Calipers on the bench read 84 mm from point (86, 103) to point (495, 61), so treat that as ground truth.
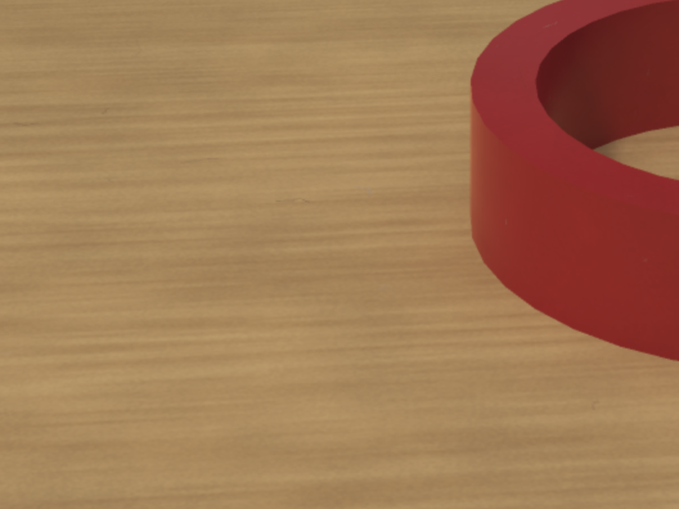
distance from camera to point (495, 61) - 416 mm
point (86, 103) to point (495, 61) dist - 84 mm
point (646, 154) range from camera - 439 mm
